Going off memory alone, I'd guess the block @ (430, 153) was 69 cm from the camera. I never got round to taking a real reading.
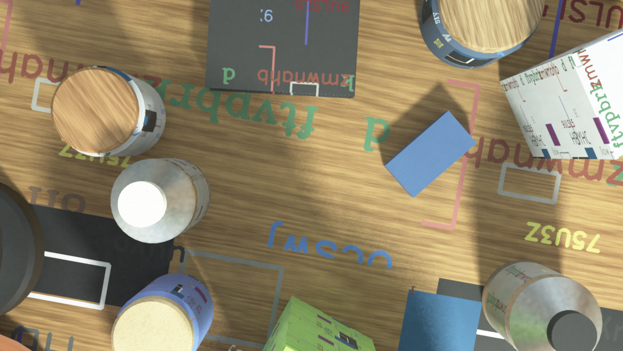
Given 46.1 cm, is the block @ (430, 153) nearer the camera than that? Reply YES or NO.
NO
